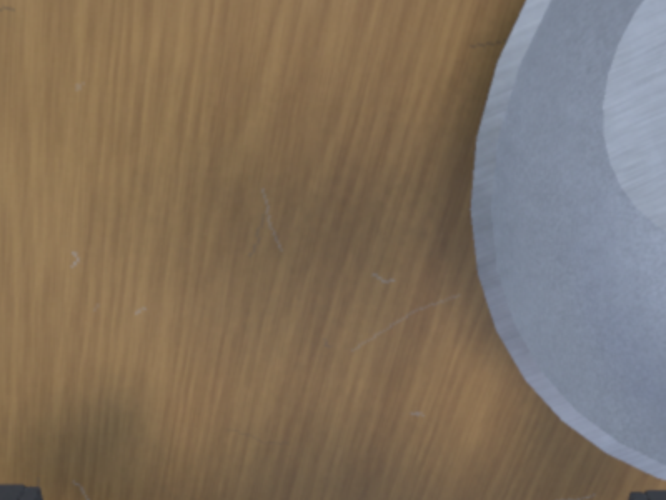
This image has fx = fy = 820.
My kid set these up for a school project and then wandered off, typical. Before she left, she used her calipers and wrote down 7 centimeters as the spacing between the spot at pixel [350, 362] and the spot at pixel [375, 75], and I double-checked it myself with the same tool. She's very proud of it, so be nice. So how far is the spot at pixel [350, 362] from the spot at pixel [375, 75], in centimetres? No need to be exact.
7 centimeters
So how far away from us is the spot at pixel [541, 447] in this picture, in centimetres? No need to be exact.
approx. 21 centimeters
